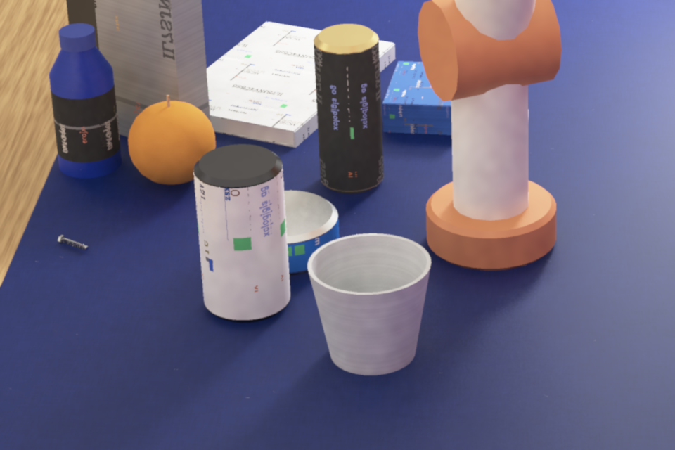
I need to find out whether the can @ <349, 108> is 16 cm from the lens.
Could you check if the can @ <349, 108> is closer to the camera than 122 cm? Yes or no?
No
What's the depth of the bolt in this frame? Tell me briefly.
The camera sees the bolt at a depth of 189 cm.
